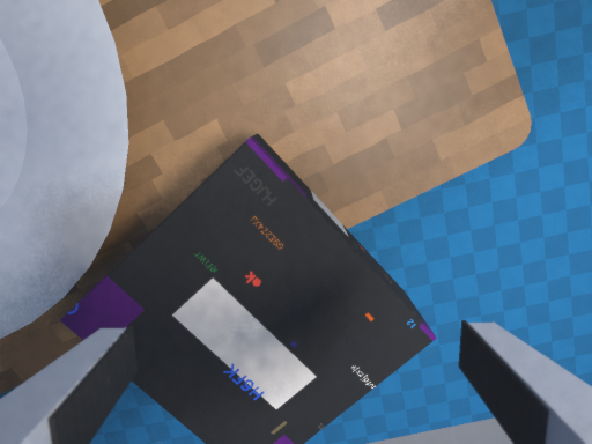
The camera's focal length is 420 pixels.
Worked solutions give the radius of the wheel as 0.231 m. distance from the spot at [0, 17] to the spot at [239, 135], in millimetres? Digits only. 125
